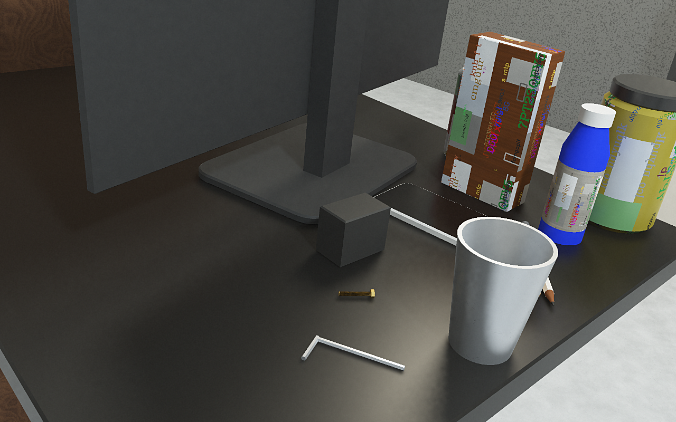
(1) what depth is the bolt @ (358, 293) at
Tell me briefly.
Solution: Around 49.6 cm.
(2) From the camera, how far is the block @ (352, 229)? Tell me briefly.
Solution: Approximately 52.1 cm.
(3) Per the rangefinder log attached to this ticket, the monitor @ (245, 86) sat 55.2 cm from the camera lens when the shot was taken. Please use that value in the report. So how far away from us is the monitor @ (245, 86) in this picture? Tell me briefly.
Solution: Using the given value, 55.2 cm.
